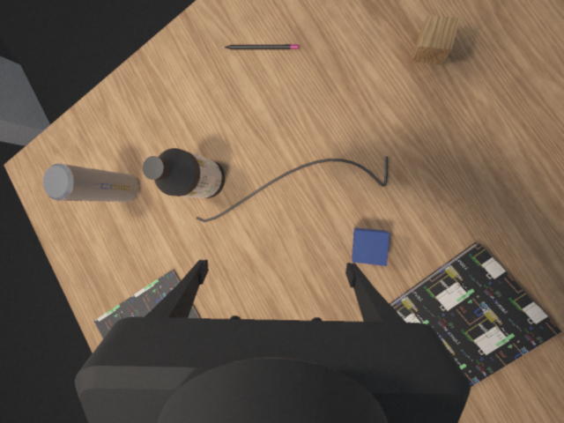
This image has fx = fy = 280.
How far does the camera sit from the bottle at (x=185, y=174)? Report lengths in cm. Close to 37.1cm.
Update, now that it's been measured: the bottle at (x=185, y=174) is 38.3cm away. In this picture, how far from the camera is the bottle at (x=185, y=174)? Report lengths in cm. The stated value is 38.3cm.
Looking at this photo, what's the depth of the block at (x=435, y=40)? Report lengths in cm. The camera is 37.3cm from the block at (x=435, y=40).
